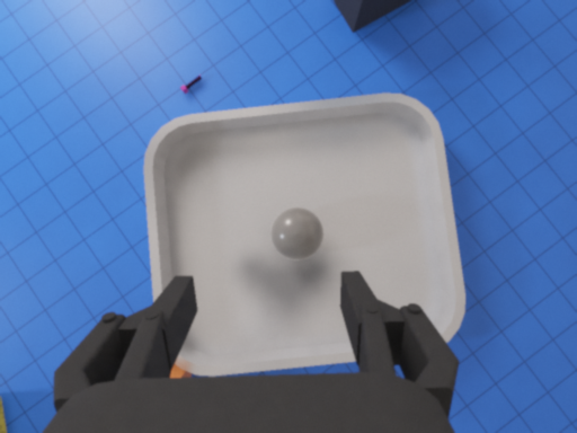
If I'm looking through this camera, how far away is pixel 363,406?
The camera is 6 centimeters from pixel 363,406.

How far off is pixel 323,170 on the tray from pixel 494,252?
About 15.3 centimeters apart.

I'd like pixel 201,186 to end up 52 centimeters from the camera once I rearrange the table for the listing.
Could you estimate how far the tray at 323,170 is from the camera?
Roughly 26 centimeters.

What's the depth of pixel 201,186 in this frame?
Pixel 201,186 sits about 26.1 centimeters away.

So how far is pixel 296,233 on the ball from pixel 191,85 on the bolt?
About 15.8 centimeters apart.

